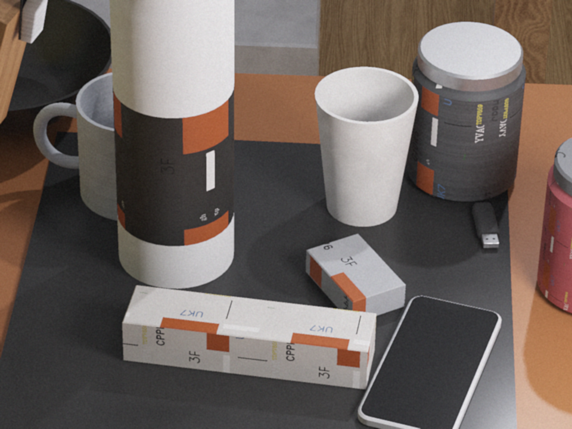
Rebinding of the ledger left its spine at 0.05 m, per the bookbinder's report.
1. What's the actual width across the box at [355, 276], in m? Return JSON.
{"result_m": 0.05}
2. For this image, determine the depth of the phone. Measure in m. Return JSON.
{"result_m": 1.59}
